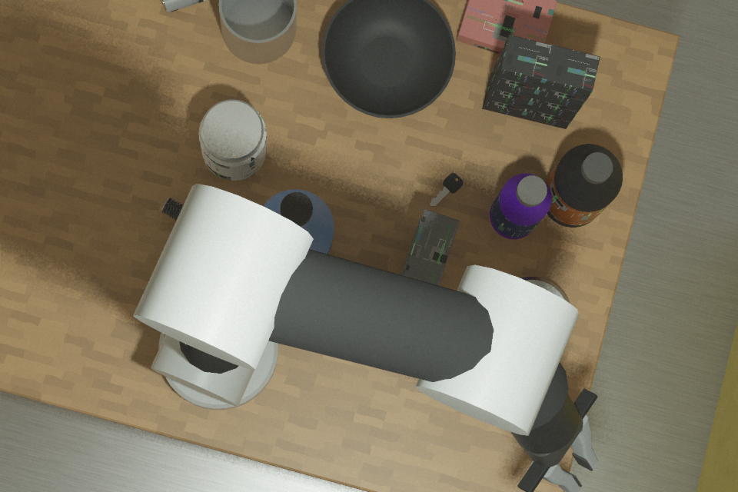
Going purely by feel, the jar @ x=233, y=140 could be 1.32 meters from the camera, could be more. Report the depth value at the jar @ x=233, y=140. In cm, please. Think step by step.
True size ≈ 6.9 cm
Endpoints: (199, 139), (266, 139)
Size in the image = 266 − 199 = 67 px
Focal length ≈ 1960 px
Depth = focal length × true size / size in the image = 1960 × 6.9 / 67 = 201.9 cm
